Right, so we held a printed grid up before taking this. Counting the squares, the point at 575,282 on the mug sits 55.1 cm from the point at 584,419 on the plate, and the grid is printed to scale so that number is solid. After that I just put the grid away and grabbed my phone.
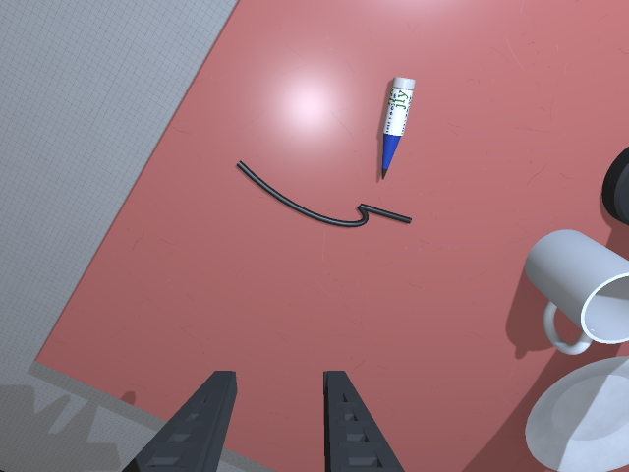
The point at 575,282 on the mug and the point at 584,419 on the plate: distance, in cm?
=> 55.1cm
